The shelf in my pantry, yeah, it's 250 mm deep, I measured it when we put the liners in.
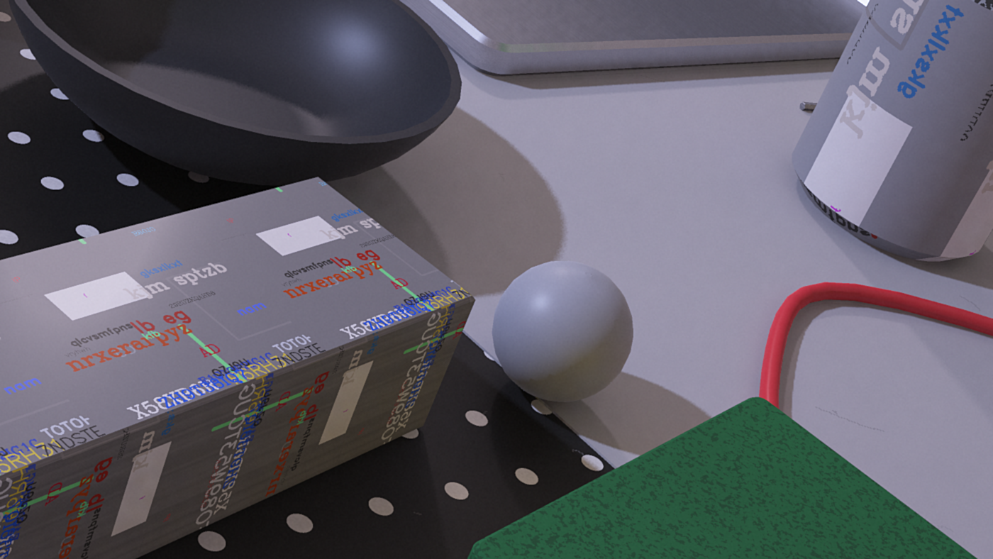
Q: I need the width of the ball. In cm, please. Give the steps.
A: Depth ~ 39.6 cm
Edges: (492, 331), (633, 331)
Size in the image = 633 - 492 = 141 px
Focal length ~ 1700 px
Physical size = depth * size in the image / focal length = 39.6 * 141 / 1700 = 3.3 cm
